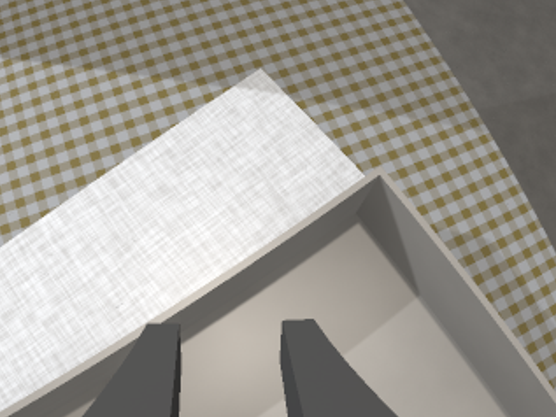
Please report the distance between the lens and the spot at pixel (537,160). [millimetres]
The spot at pixel (537,160) sits about 1314 millimeters away.
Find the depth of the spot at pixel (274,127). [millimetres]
345 millimeters from the camera.
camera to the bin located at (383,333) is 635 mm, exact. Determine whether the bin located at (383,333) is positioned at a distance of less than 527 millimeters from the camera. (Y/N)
N
